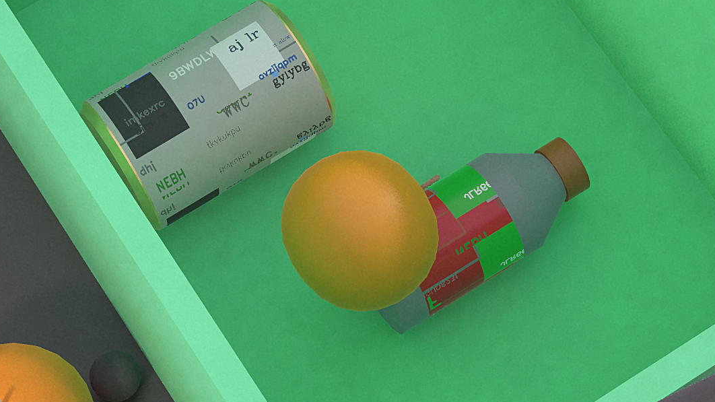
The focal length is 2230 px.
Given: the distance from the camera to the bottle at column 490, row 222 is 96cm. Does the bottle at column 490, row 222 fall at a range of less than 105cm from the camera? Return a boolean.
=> true
